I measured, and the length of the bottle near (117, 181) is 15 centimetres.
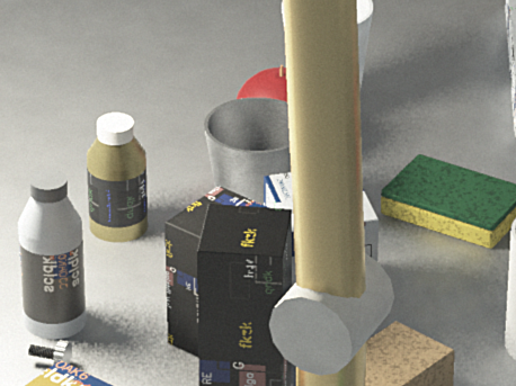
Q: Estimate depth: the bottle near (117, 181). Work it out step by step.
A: Actual span ~ 15.0 cm (your figure)
Opposite edges: (114, 114), (119, 241)
Span in the image = sqrt((119 - 114)**2 + (241 - 114)**2) = 127 px
Focal length ~ 3090 px
Distance from the camera = focal length * actual span / span in the image = 3090 * 15.0 / 127 = 365.0 cm
